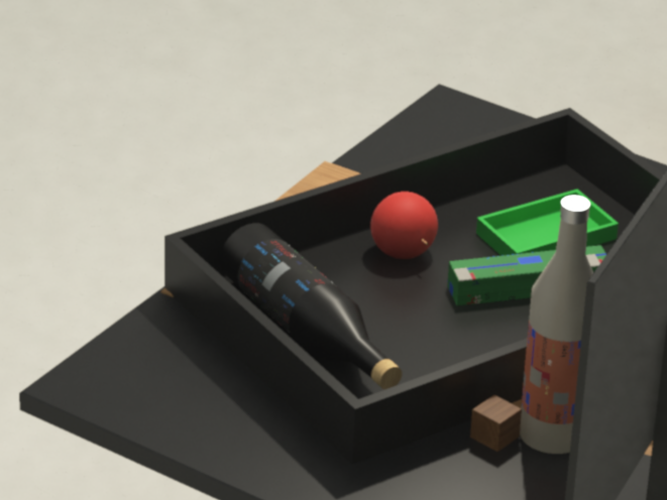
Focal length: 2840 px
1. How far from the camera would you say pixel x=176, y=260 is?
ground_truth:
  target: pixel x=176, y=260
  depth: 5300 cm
Roughly 332 cm. The 5300 cm figure must have the wrong number or unit.
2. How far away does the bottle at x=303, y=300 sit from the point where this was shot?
Roughly 323 cm.
